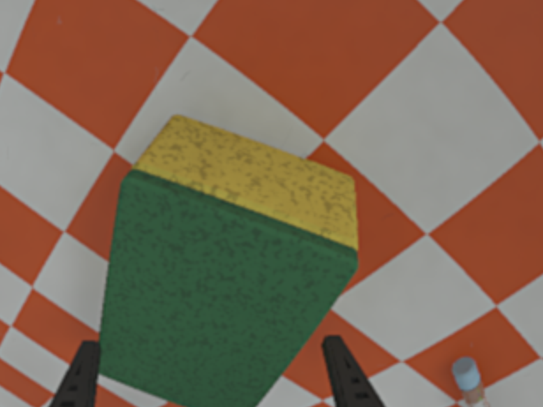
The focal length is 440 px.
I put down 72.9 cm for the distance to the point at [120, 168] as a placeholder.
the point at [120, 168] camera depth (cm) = 14.2
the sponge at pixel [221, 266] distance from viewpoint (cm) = 10.6
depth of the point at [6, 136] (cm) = 14
